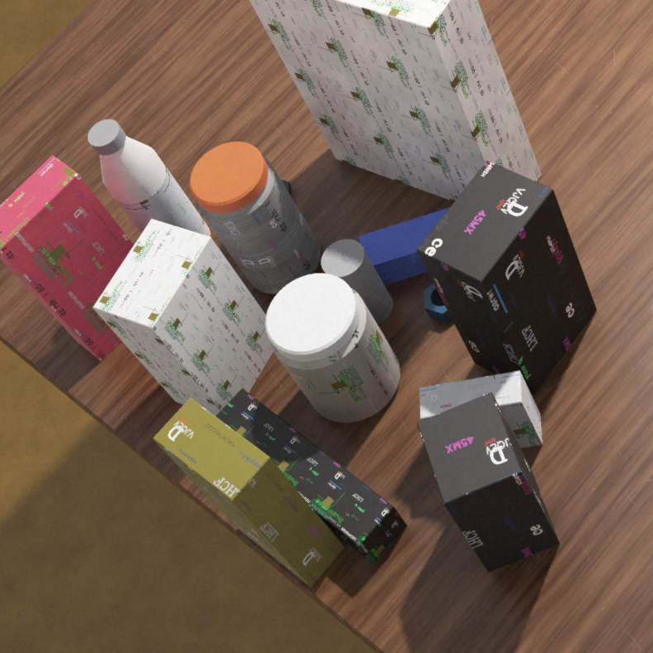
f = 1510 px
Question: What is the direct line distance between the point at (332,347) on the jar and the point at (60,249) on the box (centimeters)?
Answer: 27.5 centimetres.

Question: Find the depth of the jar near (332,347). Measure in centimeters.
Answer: 119.7 centimetres.

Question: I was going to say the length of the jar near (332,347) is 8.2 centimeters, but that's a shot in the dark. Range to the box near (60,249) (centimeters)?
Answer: 129.7 centimetres.

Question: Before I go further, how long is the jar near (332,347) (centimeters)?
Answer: 13.4 centimetres.

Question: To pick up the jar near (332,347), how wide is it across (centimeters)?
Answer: 8.1 centimetres.

